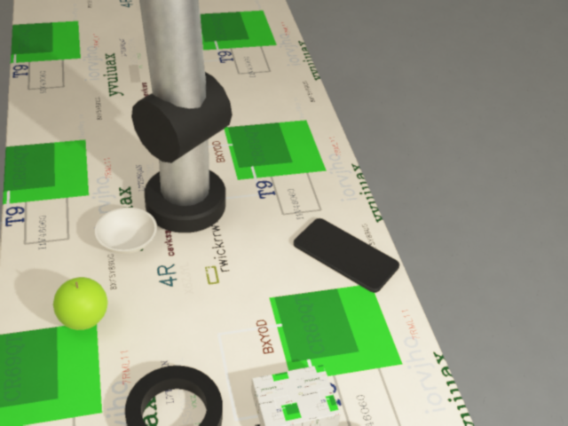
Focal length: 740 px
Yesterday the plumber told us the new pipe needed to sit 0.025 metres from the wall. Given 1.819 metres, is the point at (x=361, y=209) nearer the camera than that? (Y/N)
Y
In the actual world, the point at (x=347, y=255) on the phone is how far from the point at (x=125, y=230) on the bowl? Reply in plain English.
The vector from the point at (x=347, y=255) on the phone to the point at (x=125, y=230) on the bowl has a length of 0.326 metres.
